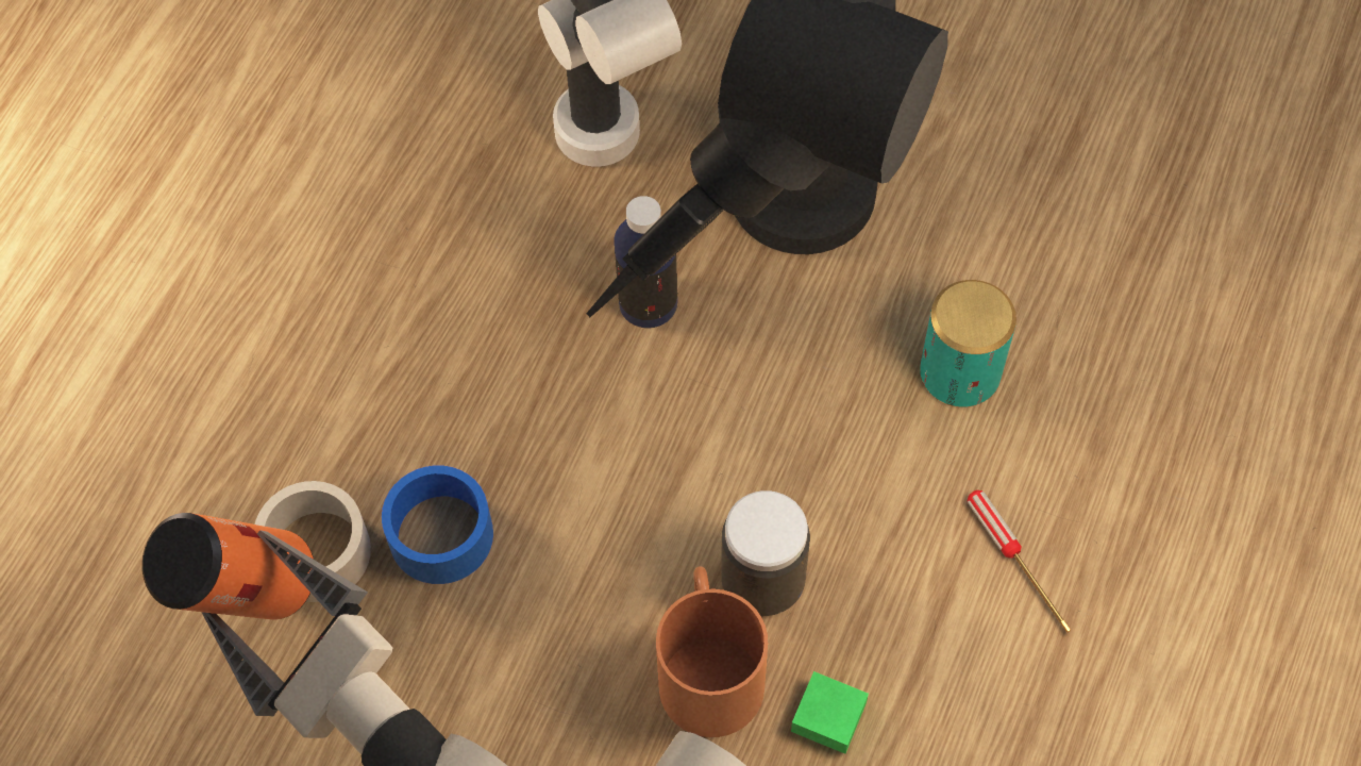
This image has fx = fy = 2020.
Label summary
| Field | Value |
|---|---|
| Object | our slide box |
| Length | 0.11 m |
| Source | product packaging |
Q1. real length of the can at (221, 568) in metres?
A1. 0.11 m

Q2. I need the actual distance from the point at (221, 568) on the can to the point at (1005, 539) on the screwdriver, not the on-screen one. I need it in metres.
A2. 0.71 m

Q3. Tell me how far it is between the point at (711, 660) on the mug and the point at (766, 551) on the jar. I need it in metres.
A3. 0.13 m

